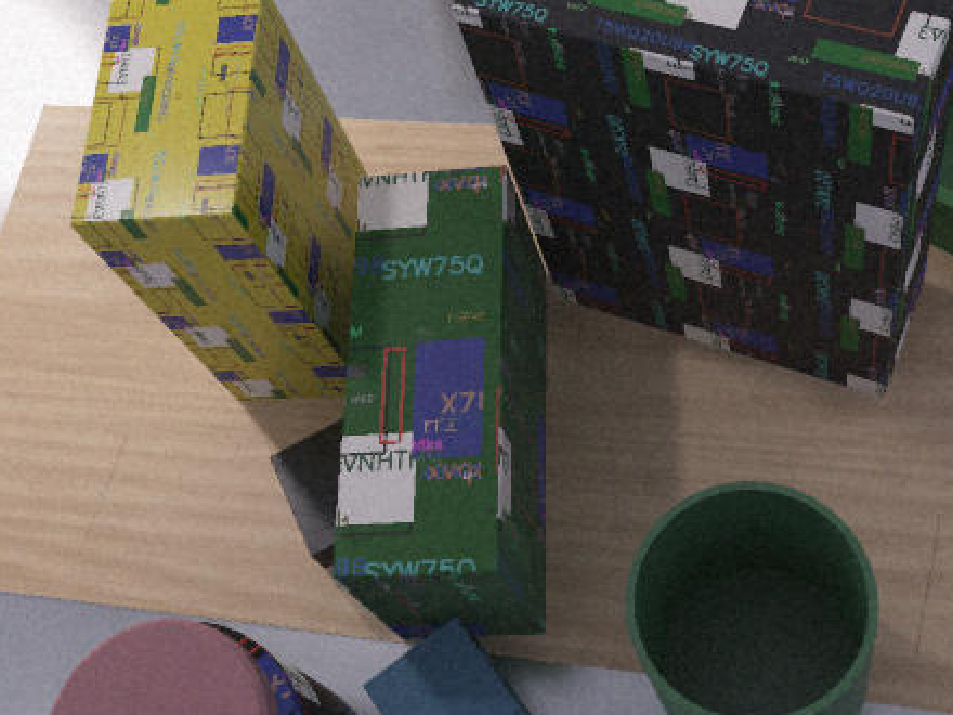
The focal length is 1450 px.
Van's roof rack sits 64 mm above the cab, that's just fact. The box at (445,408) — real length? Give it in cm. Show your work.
Depth ≈ 56.4 cm
Edge pixels: (439, 172), (439, 627)
Apparent span = 627 - 172 = 455 px
Actual span = depth · apparent span / focal length = 56.4 · 455 / 1450 = 17.7 cm
